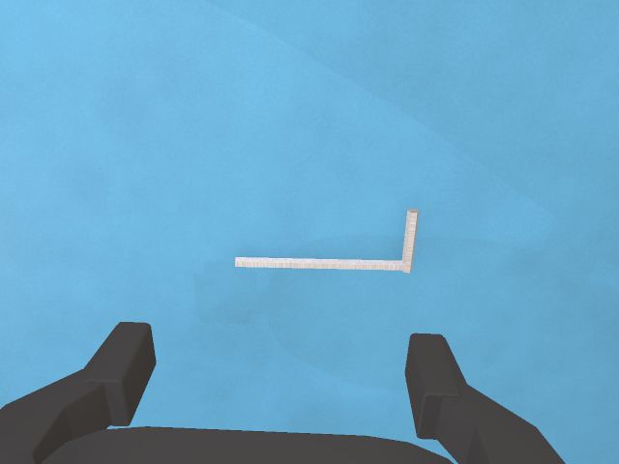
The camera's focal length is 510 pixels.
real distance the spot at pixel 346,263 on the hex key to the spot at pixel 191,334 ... 7.3 centimetres
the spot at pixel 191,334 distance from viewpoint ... 21.3 centimetres
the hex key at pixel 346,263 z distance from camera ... 19.4 centimetres
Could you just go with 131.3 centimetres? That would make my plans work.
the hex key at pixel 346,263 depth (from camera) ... 19.4 centimetres
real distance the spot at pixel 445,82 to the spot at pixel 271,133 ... 6 centimetres
